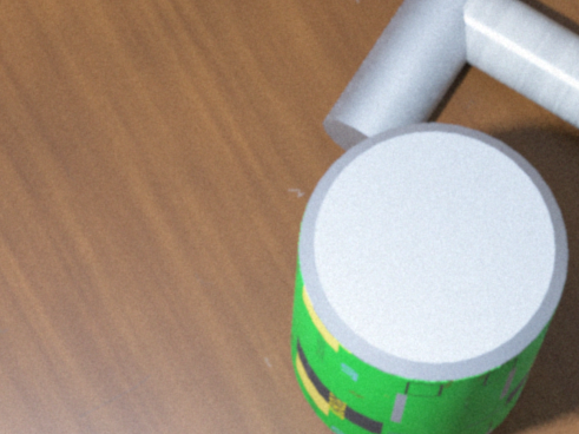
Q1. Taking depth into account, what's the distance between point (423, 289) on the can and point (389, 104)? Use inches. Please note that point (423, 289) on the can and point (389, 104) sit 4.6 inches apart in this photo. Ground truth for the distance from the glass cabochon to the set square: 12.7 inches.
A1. 4.6 inches.

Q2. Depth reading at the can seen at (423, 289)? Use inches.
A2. About 31 inches.

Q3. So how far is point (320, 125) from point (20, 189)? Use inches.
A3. About 3.8 inches.

